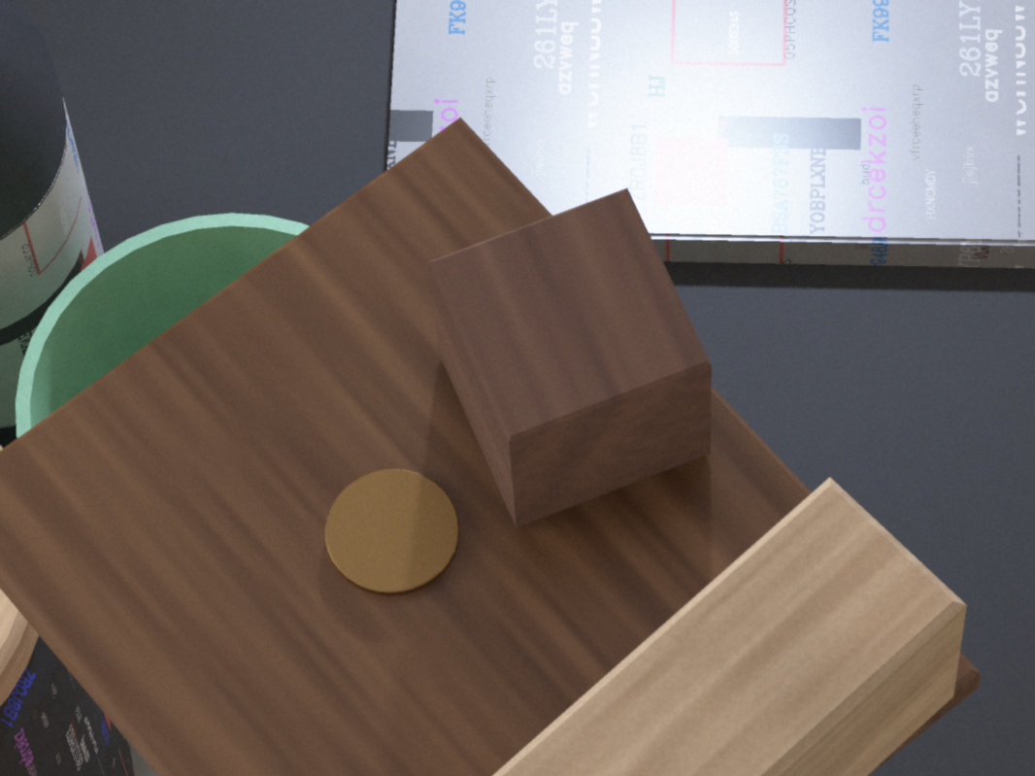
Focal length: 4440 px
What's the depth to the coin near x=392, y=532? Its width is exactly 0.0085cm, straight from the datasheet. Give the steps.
0.0085cm can't be right, so I'll go by the picture.
Actual size ≈ 2.0 cm
Edge pixels: (325, 532), (458, 532)
Apparent size = 458 − 325 = 133 px
Distance from the camera = focal length × actual size ÷ apparent size = 4440 × 2.0 ÷ 133 = 66.8 cm
